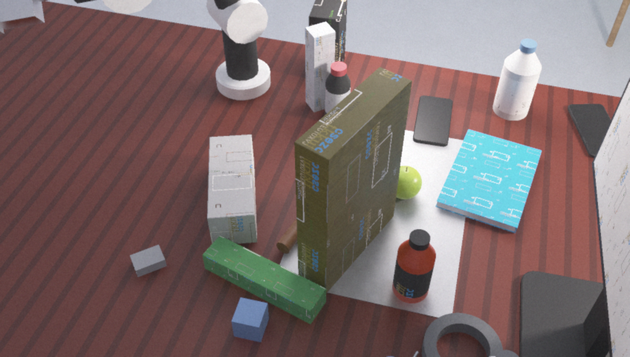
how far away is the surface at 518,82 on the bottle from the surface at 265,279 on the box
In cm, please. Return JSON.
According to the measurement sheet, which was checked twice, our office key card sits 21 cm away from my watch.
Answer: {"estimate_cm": 62.1}
